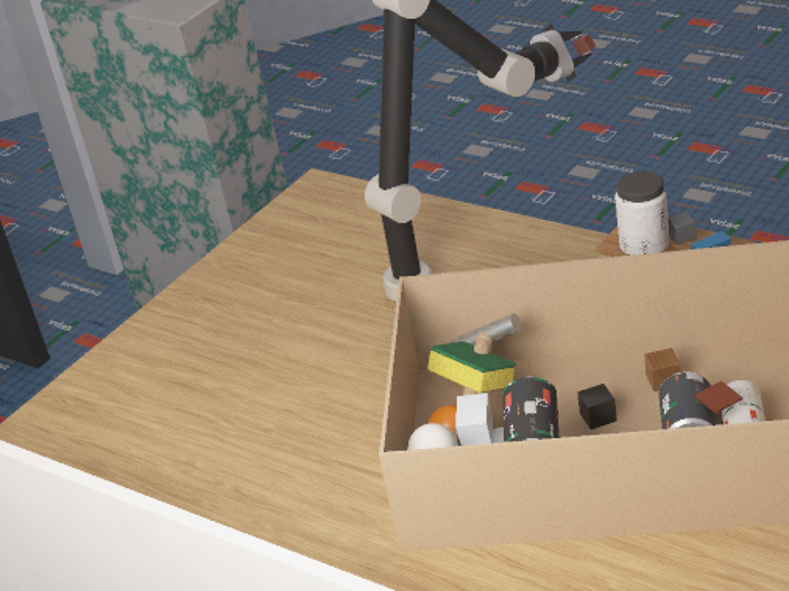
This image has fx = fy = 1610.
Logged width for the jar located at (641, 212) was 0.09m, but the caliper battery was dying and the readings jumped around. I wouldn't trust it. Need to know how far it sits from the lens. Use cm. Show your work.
True span ~ 7.1 cm
Edge pixels: (618, 214), (666, 211)
Span in the image = sqrt((666 - 618)**2 + (214 - 211)**2) = 48 px
Depth = focal length * true span / span in the image = 1610 * 7.1 / 48 = 238.1 cm
